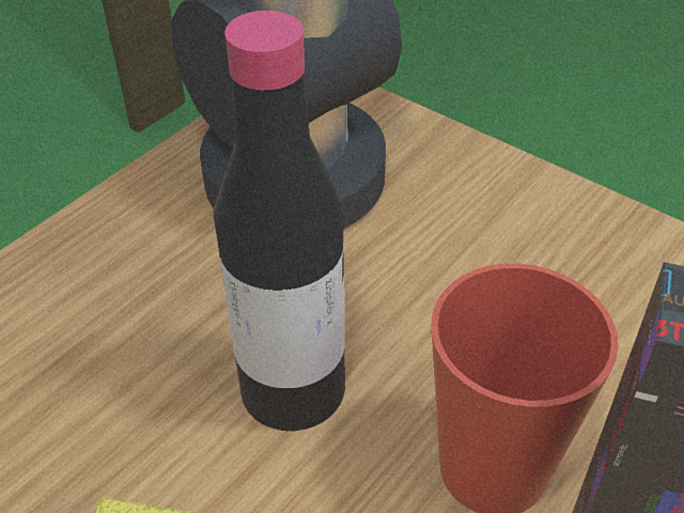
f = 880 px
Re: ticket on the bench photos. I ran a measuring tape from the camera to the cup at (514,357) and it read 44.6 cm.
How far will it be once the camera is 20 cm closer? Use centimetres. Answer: 24.6 cm
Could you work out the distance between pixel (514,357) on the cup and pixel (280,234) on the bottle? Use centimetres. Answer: around 14.6 cm
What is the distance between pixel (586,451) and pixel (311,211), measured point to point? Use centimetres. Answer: around 21.2 cm
